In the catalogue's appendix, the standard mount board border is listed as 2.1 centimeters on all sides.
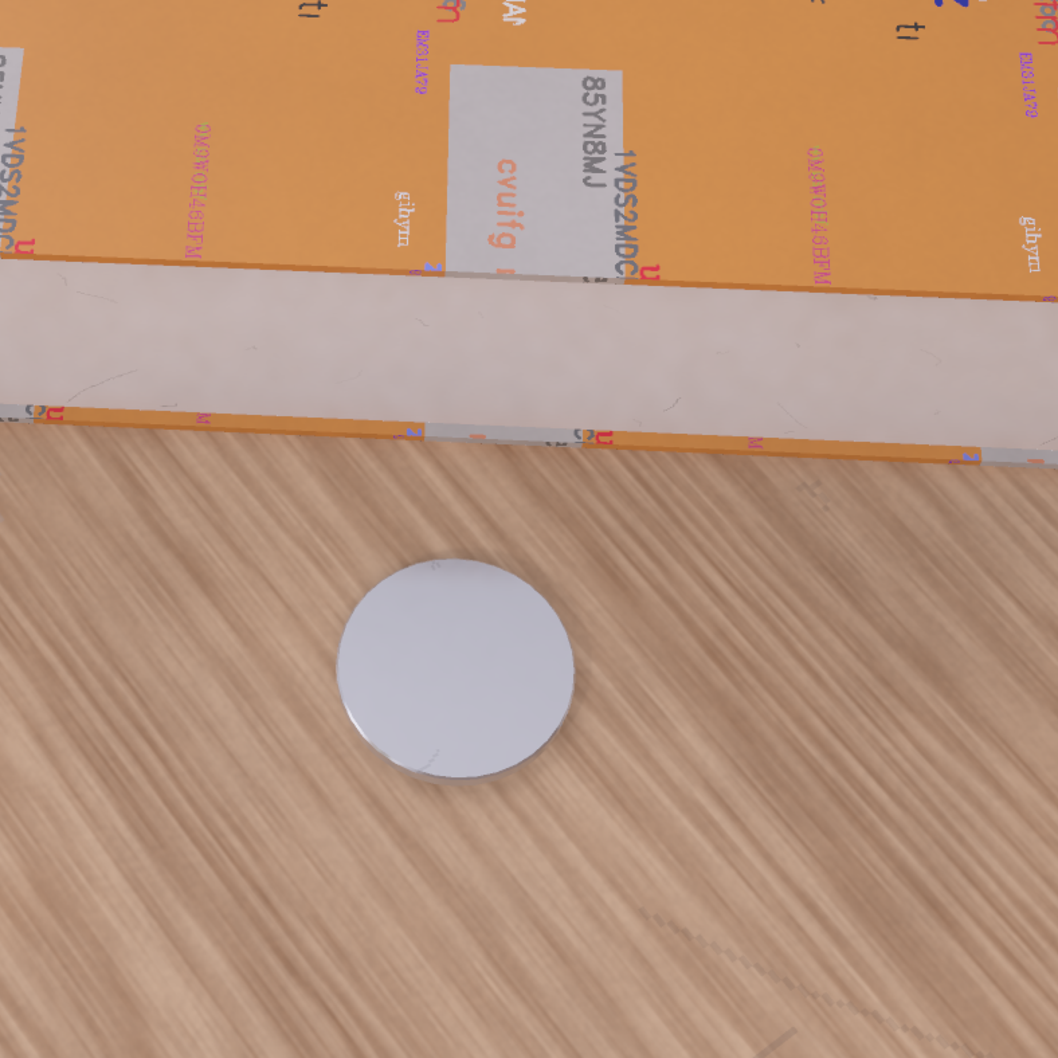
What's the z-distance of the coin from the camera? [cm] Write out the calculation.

Actual span ≈ 2.2 cm
Endpoints: (336, 672), (575, 672)
Span in pixels = 575 - 336 = 239 px
Focal length ≈ 2330 px
Depth = focal length · actual span / span in pixels = 2330 · 2.2 / 239 = 21.4 cm
